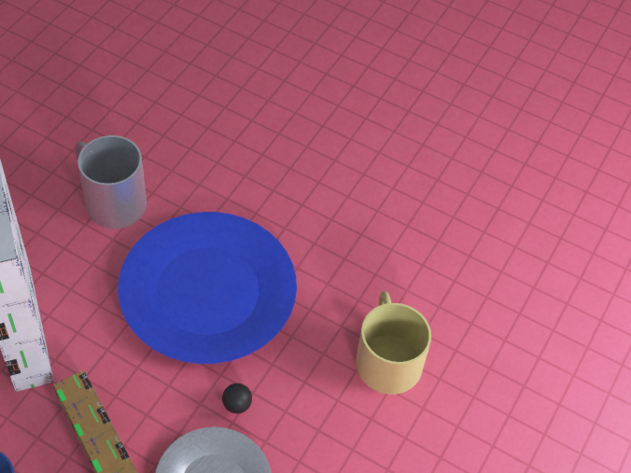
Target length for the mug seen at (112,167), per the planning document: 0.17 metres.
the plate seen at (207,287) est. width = 0.25 metres.
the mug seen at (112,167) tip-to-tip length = 0.13 metres.
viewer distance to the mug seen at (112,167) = 1.66 metres.
